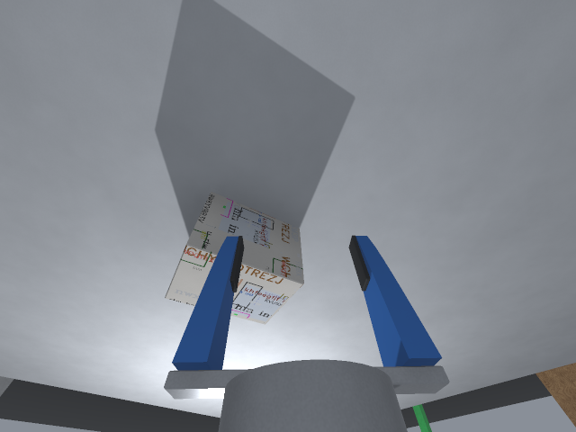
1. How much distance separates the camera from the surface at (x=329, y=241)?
approx. 24.8 cm
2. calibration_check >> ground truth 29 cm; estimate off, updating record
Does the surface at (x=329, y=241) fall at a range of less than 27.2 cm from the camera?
no
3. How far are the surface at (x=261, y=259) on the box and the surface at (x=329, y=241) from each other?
approx. 11.1 cm
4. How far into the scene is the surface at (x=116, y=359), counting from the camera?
approx. 48.3 cm
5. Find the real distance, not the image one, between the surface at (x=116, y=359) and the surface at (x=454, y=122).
approx. 68.5 cm
